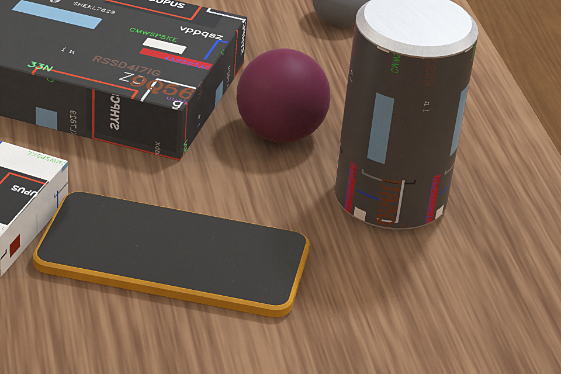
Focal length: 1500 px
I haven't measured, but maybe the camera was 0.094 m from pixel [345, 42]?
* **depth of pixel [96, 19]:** 0.941 m
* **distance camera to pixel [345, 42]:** 1.014 m
